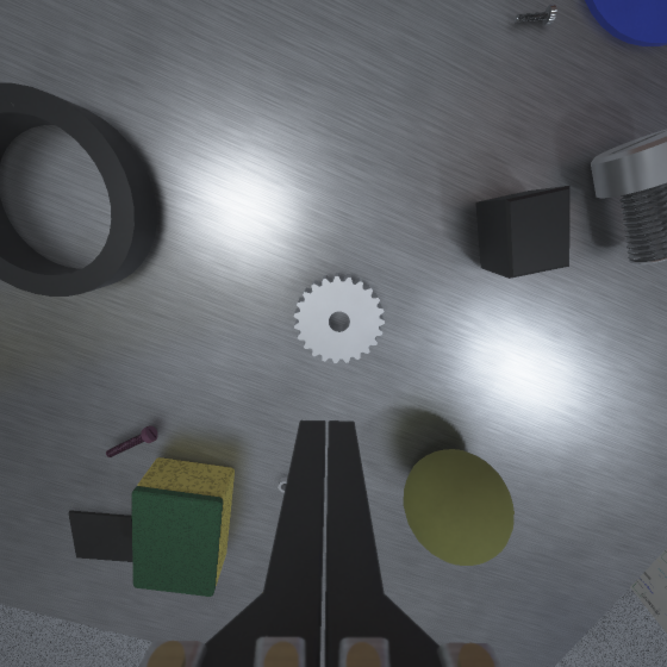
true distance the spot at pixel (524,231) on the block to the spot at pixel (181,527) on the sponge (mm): 267
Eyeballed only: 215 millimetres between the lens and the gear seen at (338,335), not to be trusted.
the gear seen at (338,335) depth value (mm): 209
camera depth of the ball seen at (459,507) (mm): 194
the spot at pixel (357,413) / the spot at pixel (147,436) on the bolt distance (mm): 143
